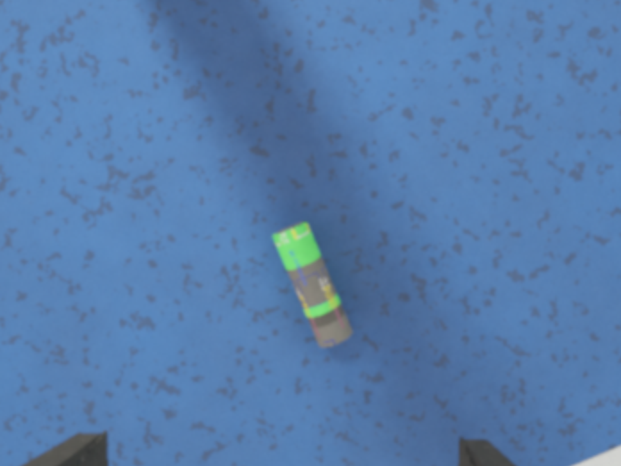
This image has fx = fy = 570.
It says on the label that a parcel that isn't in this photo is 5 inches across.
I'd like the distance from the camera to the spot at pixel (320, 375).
About 13.6 inches
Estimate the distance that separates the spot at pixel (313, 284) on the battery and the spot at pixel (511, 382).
About 5.3 inches
